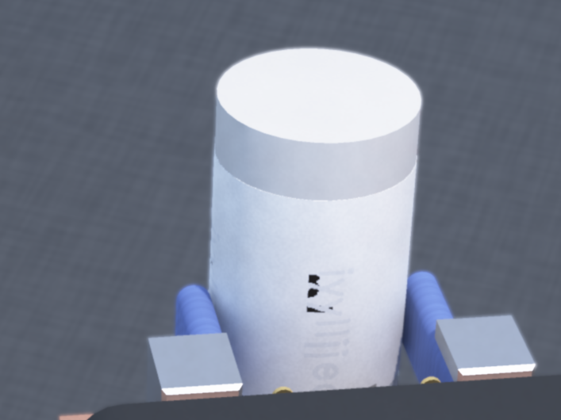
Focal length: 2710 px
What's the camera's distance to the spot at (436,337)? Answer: 635 mm.
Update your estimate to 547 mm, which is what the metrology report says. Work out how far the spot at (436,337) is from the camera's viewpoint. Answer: 547 mm.
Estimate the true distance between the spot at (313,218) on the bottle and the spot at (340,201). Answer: 6 mm.
